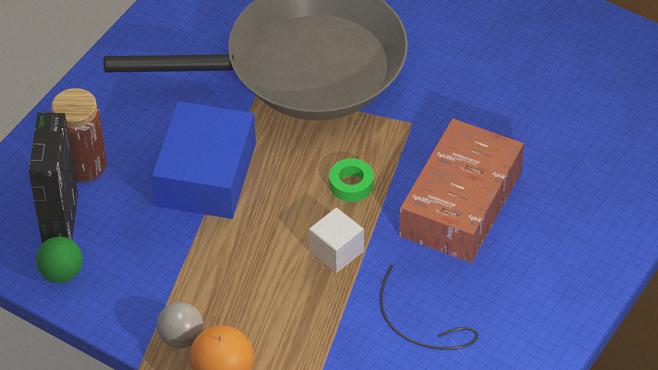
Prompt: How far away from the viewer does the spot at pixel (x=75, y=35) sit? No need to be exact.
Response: 419 centimeters.

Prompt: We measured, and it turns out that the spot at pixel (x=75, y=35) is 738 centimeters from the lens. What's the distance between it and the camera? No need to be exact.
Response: 738 centimeters.

